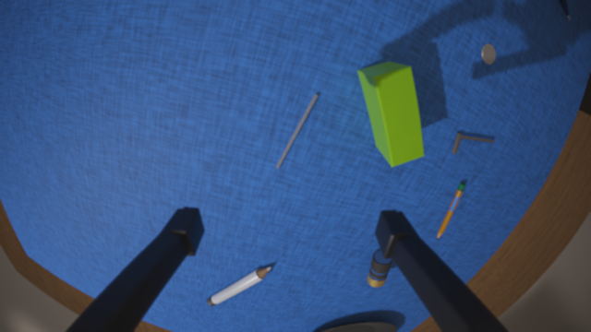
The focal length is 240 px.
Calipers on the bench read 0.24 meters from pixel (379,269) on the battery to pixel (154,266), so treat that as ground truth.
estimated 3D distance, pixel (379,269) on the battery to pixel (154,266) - 0.24 meters
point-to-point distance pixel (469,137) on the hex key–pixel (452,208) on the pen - 0.082 meters
